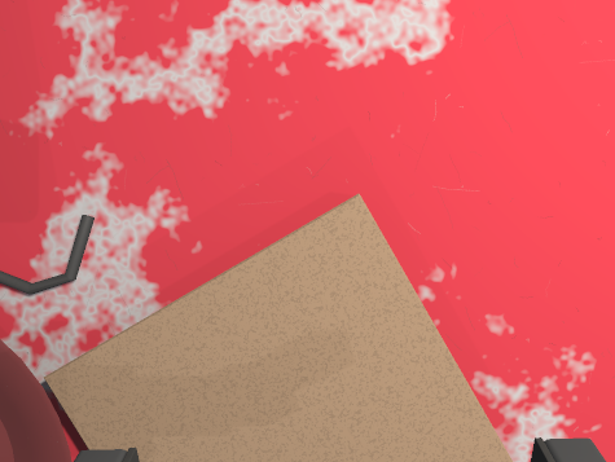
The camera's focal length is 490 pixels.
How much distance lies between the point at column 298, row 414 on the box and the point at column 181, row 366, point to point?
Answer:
53 millimetres
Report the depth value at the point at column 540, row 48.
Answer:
214 millimetres
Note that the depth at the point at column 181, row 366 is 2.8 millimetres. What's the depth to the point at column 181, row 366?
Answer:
It looks closer to 207 millimetres, so I'd double-check that 2.8 millimetres.
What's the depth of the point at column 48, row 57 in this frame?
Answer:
230 millimetres
